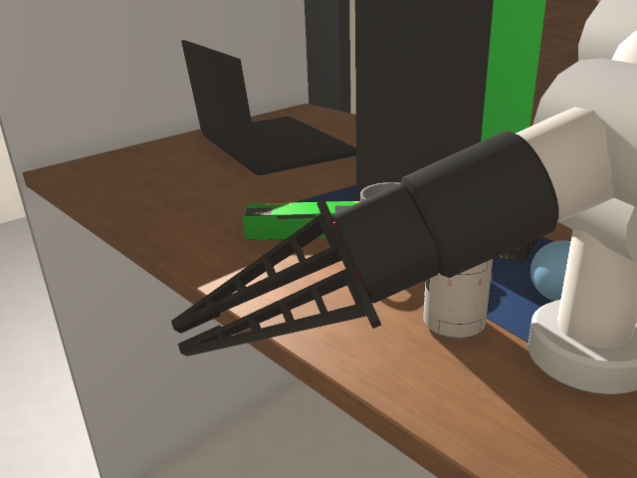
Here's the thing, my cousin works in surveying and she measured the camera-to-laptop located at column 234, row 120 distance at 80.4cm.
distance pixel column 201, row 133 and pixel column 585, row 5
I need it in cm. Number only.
94.2
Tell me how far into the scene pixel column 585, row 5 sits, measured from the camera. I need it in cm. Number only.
131.9
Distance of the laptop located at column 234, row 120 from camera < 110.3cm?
yes
